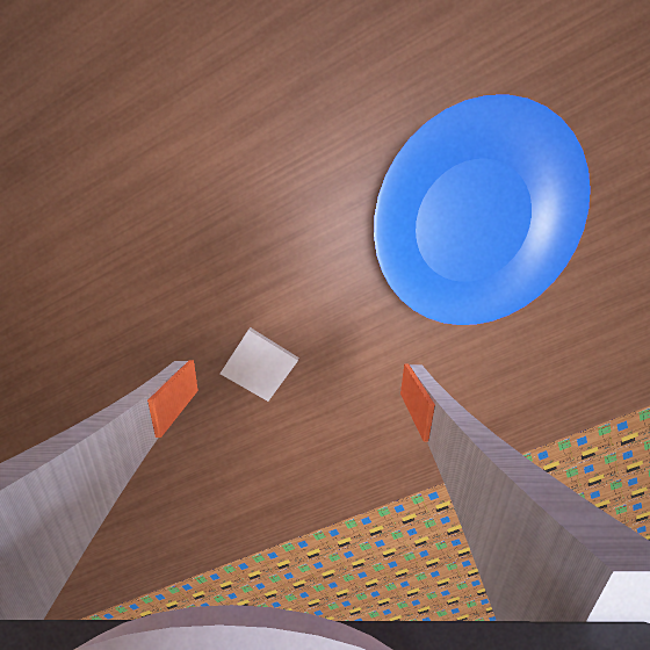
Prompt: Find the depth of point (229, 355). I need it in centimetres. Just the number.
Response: 26.7

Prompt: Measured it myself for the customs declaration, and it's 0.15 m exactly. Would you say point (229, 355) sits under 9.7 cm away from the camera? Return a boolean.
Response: False

